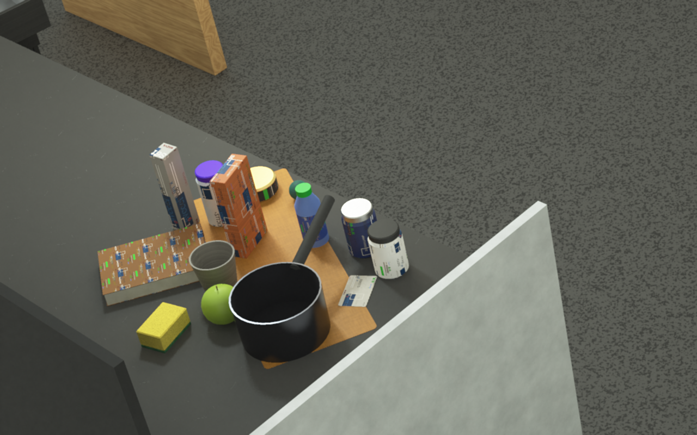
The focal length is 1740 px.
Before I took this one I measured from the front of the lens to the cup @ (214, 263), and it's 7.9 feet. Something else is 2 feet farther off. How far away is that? 9.9 feet.
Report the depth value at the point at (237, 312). 7.5 feet.
